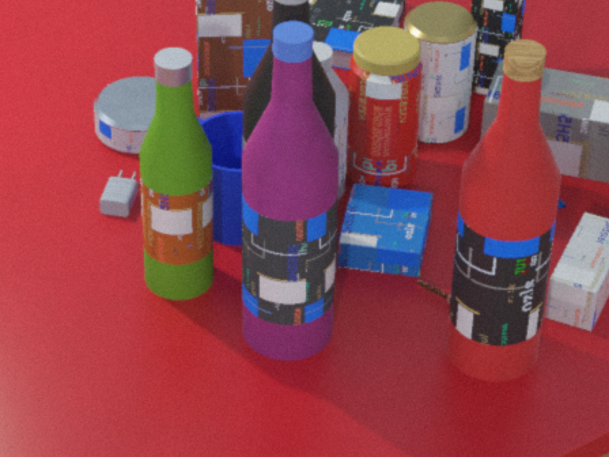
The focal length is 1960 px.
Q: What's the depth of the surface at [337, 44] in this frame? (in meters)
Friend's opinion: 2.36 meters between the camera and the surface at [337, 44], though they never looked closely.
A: 1.94
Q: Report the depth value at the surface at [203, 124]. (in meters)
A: 1.73
